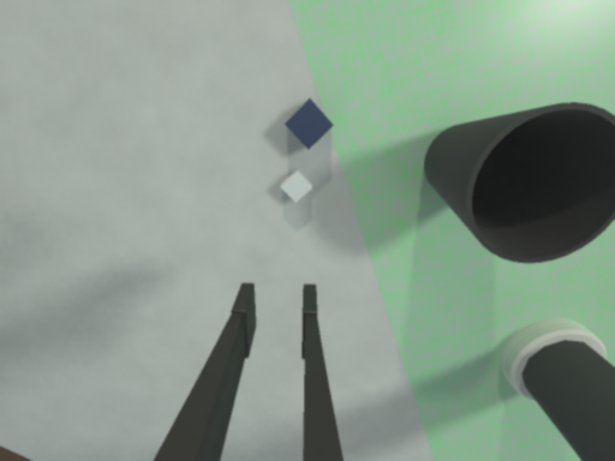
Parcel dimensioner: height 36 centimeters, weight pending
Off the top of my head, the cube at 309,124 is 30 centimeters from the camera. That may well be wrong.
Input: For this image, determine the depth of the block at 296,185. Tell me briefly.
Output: 25 centimeters.
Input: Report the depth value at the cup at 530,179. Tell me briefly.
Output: Roughly 22 centimeters from the viewpoint.
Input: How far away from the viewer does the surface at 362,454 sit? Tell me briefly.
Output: Close to 38 centimeters.
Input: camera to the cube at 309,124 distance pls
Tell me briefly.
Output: It's roughly 22 centimeters from the lens.
